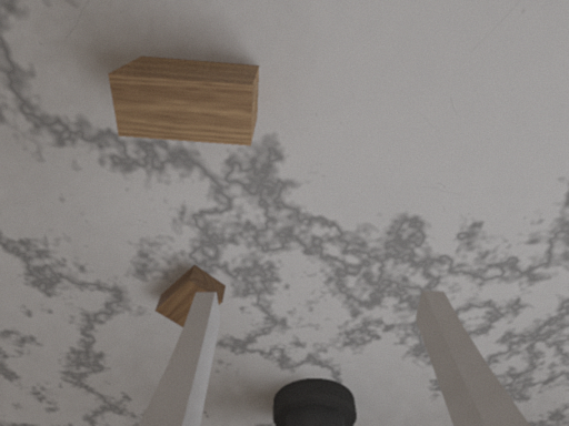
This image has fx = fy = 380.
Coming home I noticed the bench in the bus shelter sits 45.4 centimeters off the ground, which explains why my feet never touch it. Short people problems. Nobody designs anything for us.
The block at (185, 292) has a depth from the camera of 30.2 centimeters.
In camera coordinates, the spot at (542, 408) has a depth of 41.7 centimeters.
